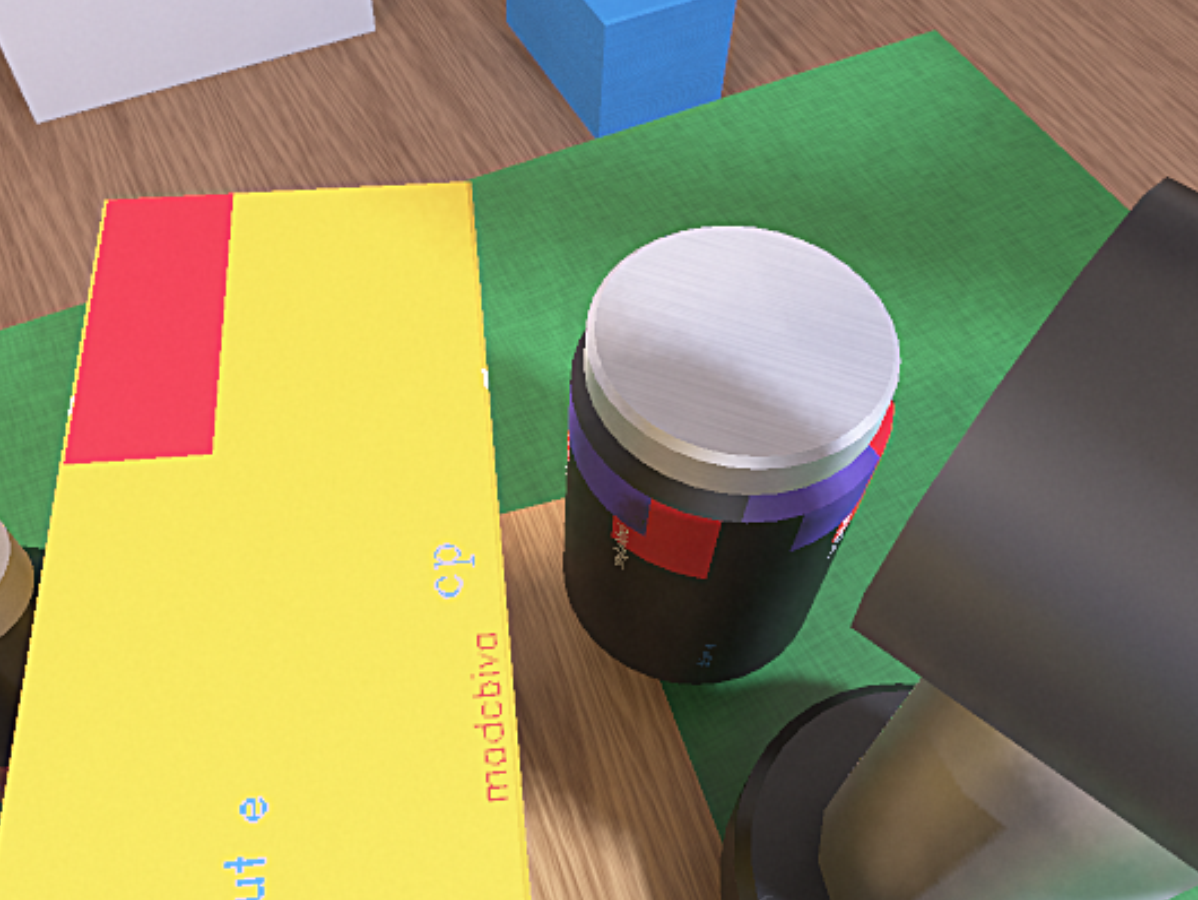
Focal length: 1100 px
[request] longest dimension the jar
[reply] 13.8cm
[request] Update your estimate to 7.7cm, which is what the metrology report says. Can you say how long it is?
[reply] 7.7cm
